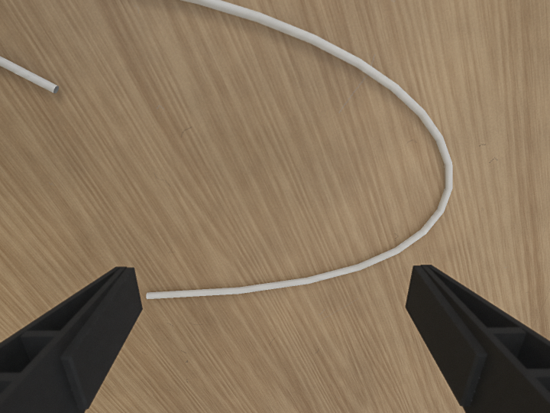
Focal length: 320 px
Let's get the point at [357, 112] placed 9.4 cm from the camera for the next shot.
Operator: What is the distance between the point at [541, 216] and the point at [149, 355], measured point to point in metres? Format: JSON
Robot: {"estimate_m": 0.223}
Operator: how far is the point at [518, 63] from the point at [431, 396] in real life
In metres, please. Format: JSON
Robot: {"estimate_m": 0.202}
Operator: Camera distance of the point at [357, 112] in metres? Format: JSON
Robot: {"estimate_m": 0.139}
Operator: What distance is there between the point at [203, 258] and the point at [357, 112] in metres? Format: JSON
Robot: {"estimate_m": 0.1}
